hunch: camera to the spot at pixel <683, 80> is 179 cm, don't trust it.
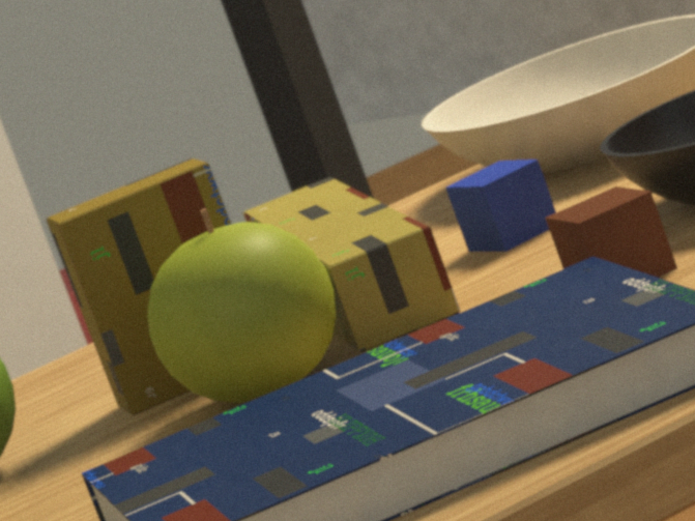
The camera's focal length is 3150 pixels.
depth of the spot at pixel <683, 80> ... 151.8 cm
